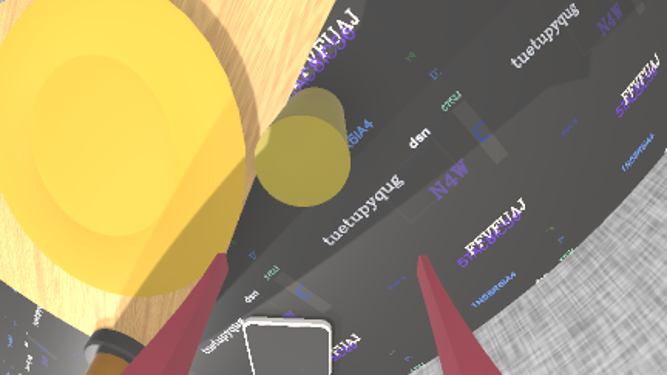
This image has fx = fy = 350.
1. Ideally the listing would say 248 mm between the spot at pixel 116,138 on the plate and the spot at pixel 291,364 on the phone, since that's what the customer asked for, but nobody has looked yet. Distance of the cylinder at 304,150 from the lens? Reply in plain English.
Along the camera's viewing axis, the cylinder at 304,150 is 122 mm out.
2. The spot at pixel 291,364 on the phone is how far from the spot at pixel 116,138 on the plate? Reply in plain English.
Straight-line distance, the spot at pixel 116,138 on the plate to the spot at pixel 291,364 on the phone: 228 mm.
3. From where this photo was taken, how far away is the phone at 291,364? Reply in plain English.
The range from the camera to the phone at 291,364 is 274 mm.
